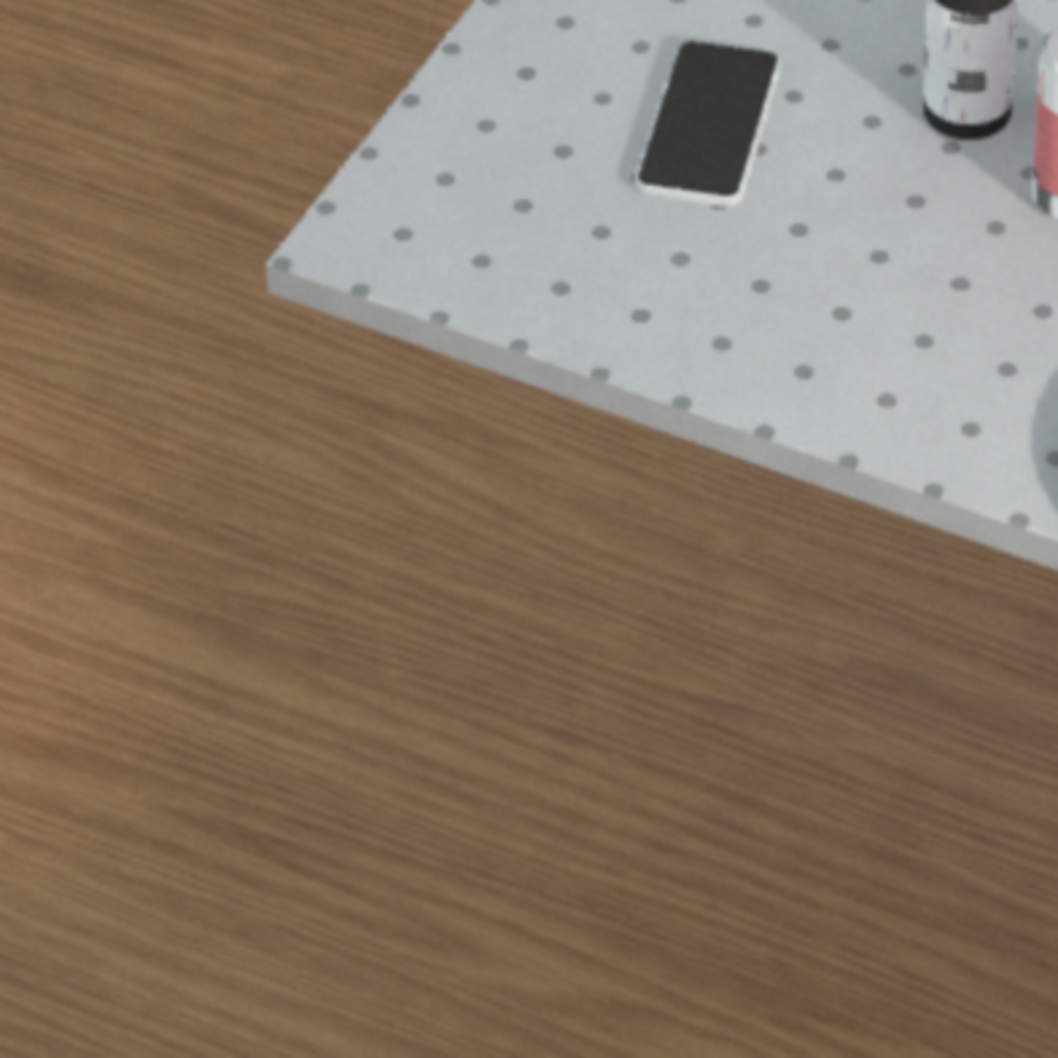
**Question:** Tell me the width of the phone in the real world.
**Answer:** 0.07 m

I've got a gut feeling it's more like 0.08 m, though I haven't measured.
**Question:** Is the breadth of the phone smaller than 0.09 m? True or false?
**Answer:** True

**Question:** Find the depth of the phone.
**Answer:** 3.03 m

